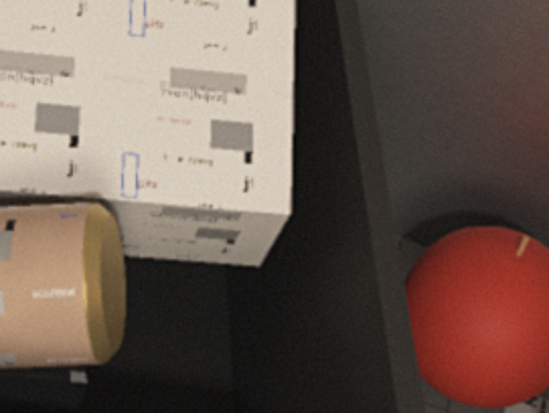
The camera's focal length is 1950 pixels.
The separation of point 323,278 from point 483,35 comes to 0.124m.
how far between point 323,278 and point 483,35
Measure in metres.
Using the given value, 0.124m.
